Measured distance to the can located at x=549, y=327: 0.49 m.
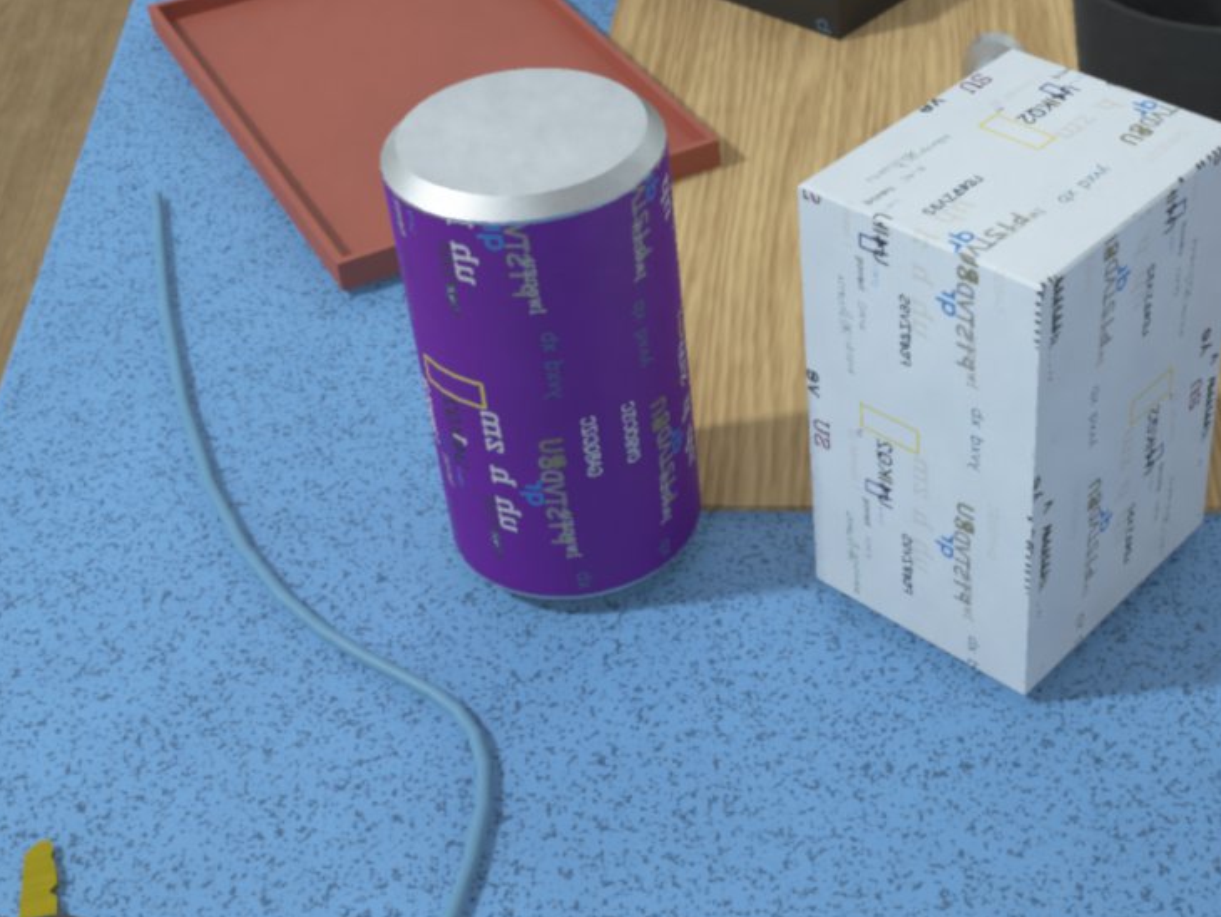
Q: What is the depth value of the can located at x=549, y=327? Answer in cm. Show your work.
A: Distance = 49.0 cm (from the question)
No estimate is needed, so the answer is 49.0 cm.
